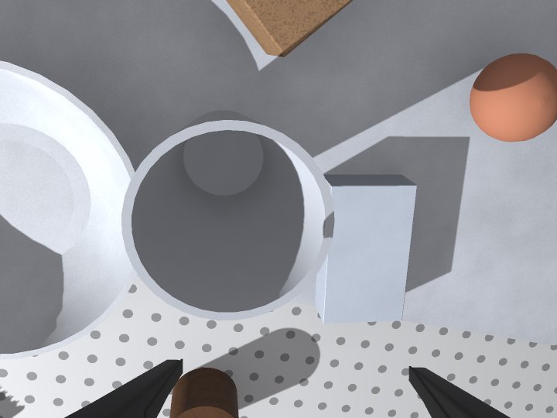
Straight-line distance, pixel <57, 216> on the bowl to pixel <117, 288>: 2 inches.
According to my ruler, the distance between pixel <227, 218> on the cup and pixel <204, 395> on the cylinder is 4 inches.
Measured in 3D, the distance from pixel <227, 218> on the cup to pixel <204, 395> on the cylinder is 4 inches.
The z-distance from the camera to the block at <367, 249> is 10 inches.
